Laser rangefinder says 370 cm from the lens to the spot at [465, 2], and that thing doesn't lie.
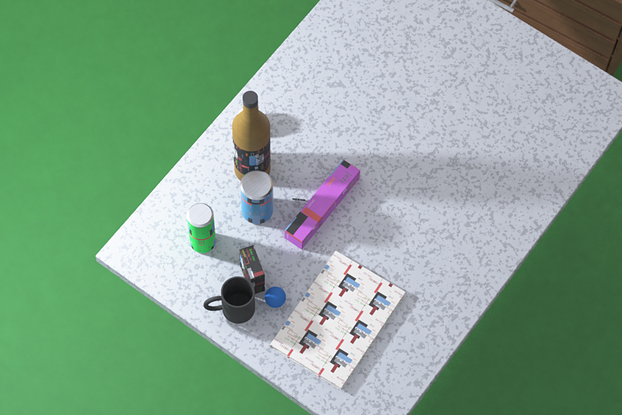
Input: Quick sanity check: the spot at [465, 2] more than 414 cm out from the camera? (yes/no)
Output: No.
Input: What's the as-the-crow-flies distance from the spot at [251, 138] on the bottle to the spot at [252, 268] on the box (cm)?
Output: 27 cm.
